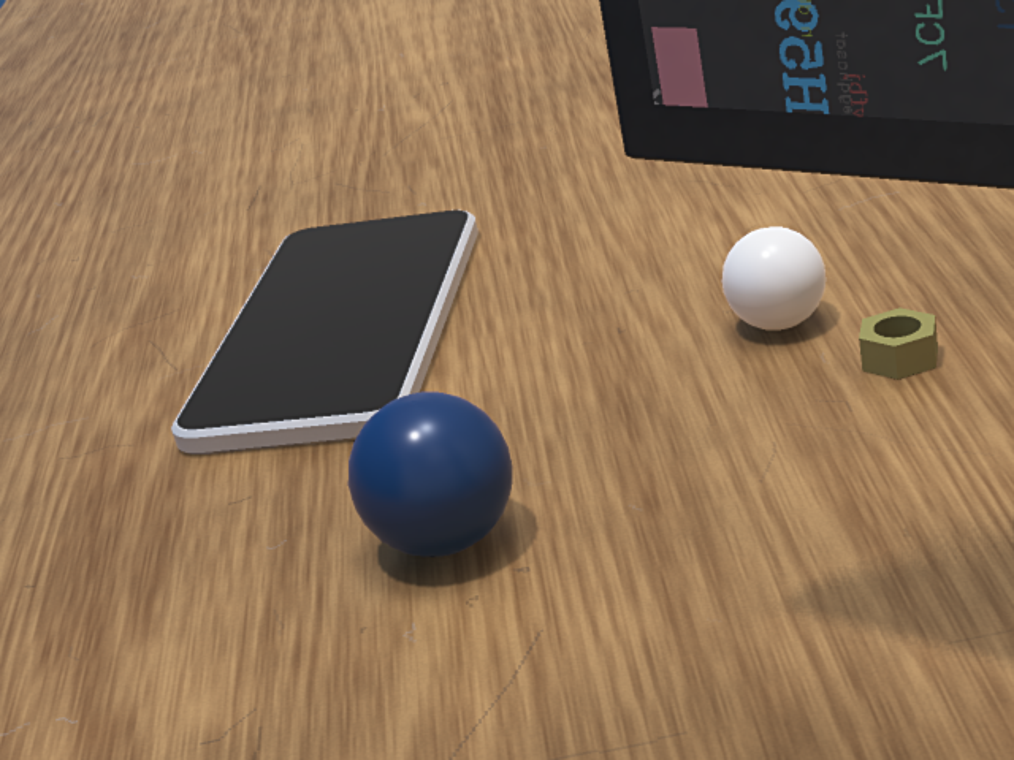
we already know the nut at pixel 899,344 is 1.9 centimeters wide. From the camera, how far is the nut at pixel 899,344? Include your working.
Actual span = 1.9 cm (your figure)
Endpoints: (861, 344), (937, 344)
Span in pixels = 937 - 861 = 76 px
Focal length: about 1780 px
Depth = focal length * actual span / span in pixels = 1780 * 1.9 / 76 = 44.5 cm
